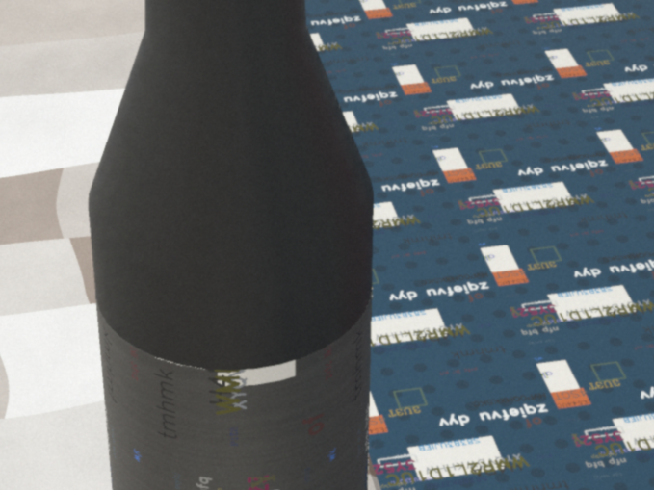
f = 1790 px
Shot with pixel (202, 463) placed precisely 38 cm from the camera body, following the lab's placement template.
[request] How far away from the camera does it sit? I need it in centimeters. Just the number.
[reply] 38
